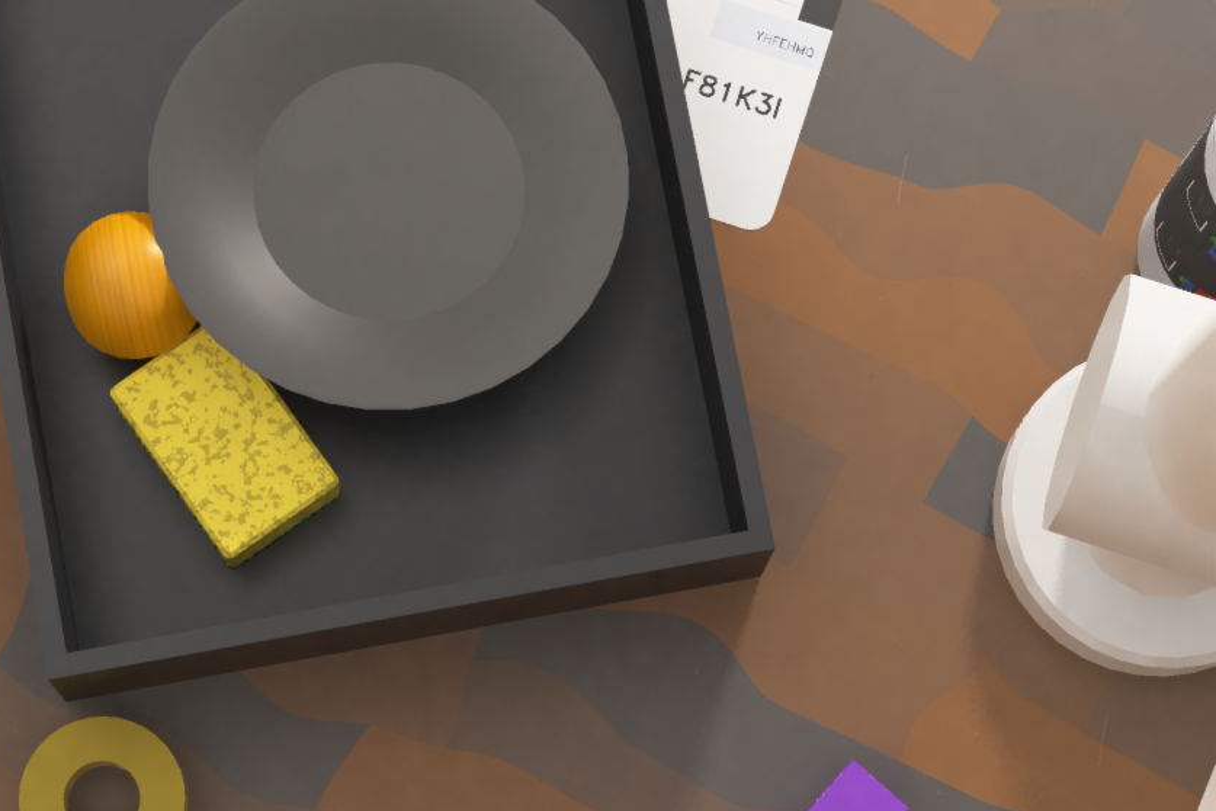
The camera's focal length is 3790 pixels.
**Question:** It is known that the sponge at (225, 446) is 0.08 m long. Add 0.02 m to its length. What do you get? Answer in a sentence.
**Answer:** Going by the figure you gave, it's 0.1 m.

